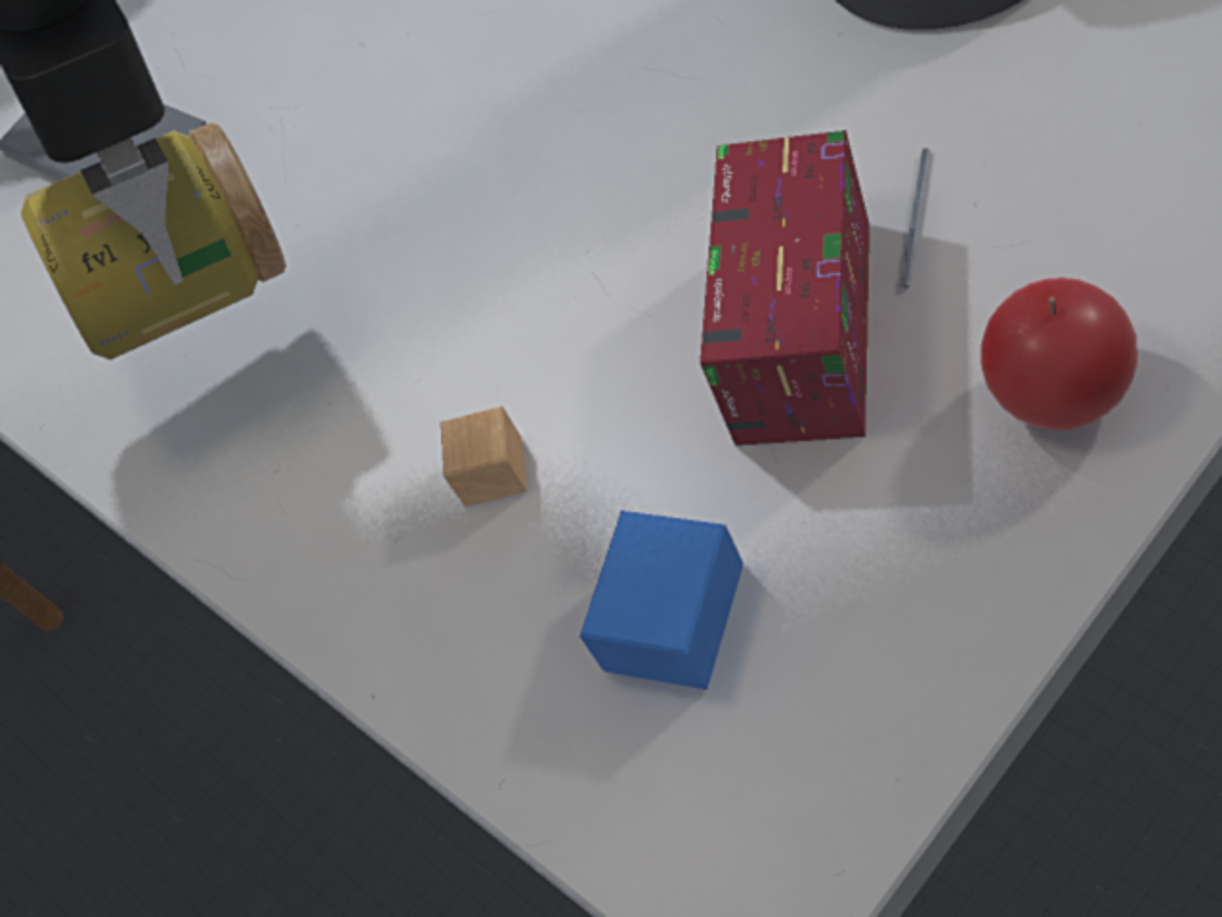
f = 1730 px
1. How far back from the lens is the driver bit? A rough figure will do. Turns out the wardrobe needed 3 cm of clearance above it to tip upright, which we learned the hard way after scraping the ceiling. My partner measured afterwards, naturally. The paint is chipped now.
Somewhere near 85 cm.
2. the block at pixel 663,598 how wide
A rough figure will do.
It's about 6 cm across.
